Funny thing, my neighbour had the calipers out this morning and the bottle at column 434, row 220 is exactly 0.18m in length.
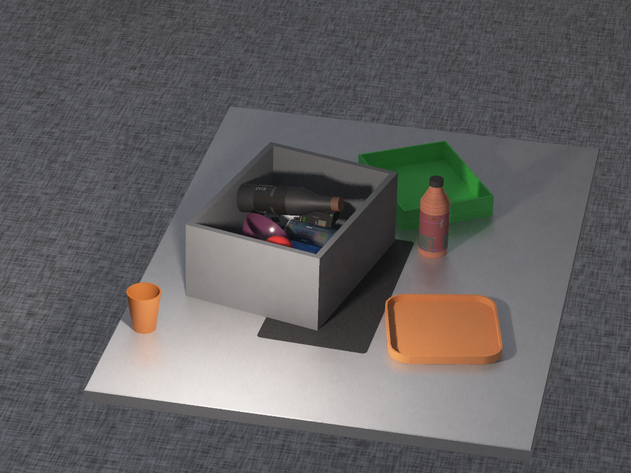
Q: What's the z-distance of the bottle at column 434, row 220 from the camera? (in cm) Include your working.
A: Physical span ~ 18.0 cm (given)
Edge pixels: (432, 258), (436, 175)
Span in the image = sqrt((436 - 432)**2 + (258 - 175)**2) = 83 px
Focal length ~ 2500 px
Distance from the camera = focal length * physical span / span in the image = 2500 * 18.0 / 83 = 542.2 cm
